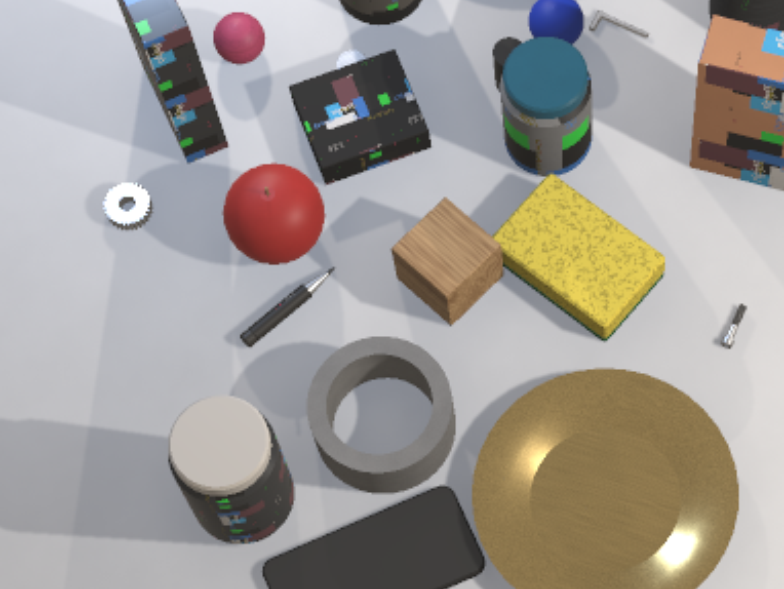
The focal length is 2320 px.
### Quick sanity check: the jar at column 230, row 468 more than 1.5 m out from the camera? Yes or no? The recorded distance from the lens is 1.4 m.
no

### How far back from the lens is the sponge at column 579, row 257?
about 1.53 m

